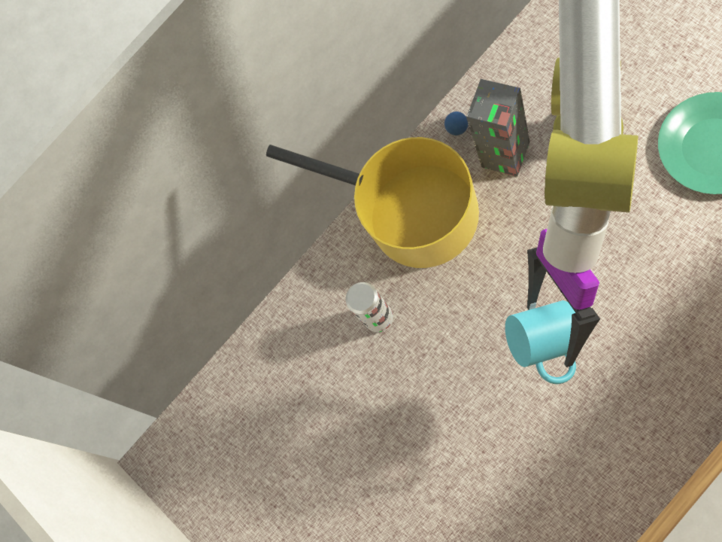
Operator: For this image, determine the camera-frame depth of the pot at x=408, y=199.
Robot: 1767 millimeters
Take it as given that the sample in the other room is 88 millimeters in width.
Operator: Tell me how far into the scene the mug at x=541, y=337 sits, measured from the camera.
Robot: 1362 millimeters
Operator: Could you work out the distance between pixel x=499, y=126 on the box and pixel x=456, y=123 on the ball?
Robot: 202 millimeters
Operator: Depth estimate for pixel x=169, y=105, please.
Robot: 1728 millimeters
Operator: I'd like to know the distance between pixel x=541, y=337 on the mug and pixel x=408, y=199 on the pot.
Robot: 489 millimeters
